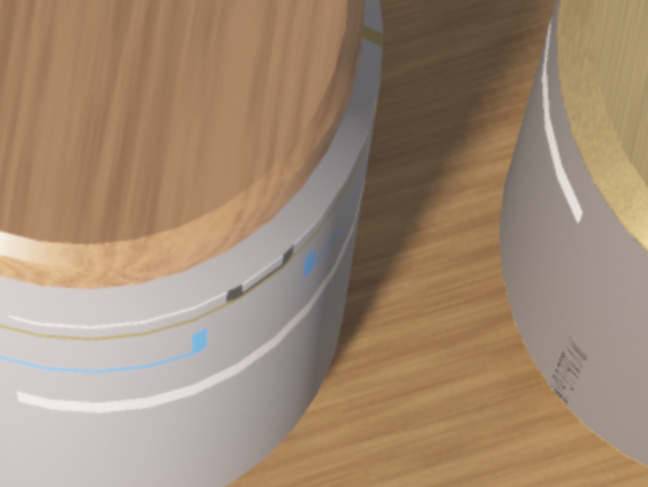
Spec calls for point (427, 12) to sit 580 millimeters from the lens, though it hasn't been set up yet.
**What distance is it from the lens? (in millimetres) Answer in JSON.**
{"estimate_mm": 647}

